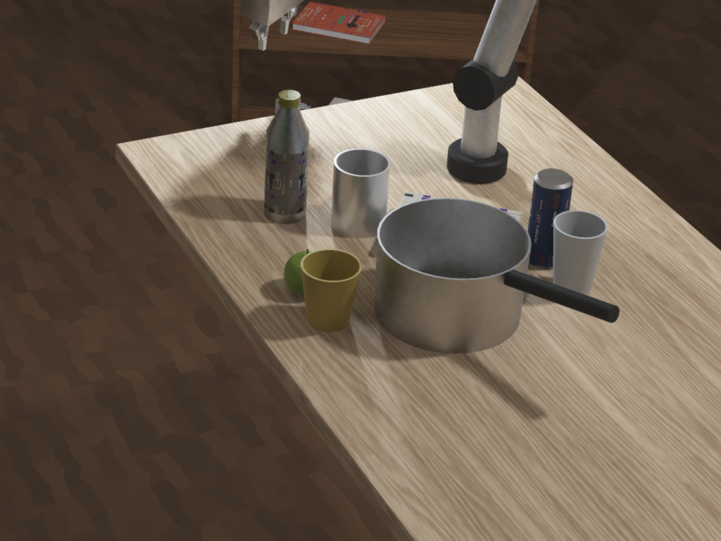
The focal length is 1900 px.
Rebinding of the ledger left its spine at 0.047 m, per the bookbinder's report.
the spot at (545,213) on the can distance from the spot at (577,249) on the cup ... 0.09 m.
